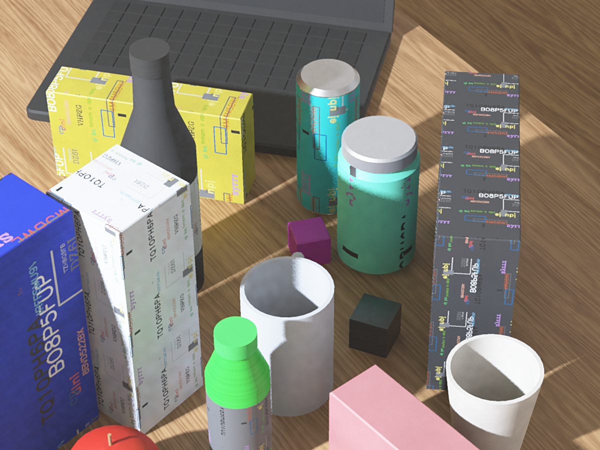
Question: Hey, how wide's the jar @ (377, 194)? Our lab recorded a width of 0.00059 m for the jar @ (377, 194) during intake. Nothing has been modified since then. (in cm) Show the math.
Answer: 0.00059 m can't be right, so I'll go by the picture.
Depth ≈ 127.3 cm
Opposite edges: (337, 194), (418, 196)
Size in pixels = √((418 − 337)² + (196 − 194)²) = 81 px
Focal length ≈ 1570 px
Real size = depth × size in pixels ÷ focal length = 127.3 × 81 ÷ 1570 = 6.6 cm
